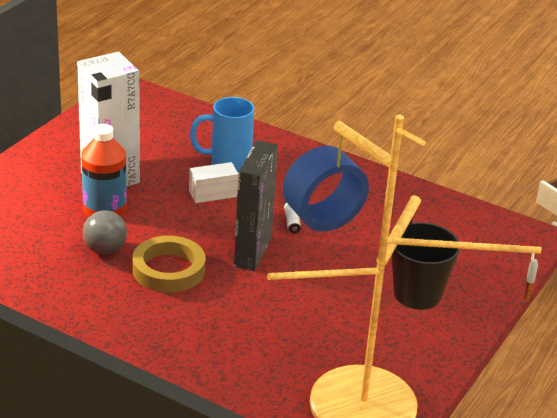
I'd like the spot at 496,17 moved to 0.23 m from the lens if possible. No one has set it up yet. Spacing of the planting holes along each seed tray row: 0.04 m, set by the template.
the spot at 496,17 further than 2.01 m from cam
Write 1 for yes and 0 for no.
1
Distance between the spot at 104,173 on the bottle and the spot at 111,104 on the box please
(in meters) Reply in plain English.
Roughly 0.11 m in a straight line.
